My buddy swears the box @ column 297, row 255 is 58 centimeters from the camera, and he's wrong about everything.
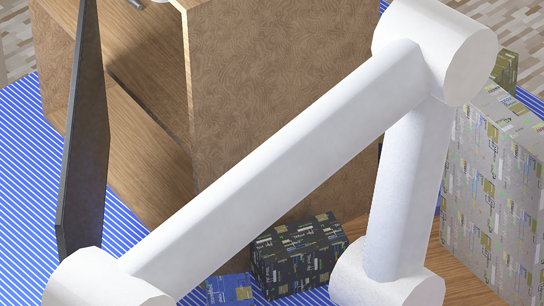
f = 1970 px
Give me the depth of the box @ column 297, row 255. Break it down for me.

True size: about 9.9 cm
Opposite edges: (290, 222), (309, 289)
Size in pixels = sqrt((309 - 290)^2 + (289 - 222)^2) = 70 px
Distance = focal length * true size / size in pixels = 1970 * 9.9 / 70 = 278.6 cm
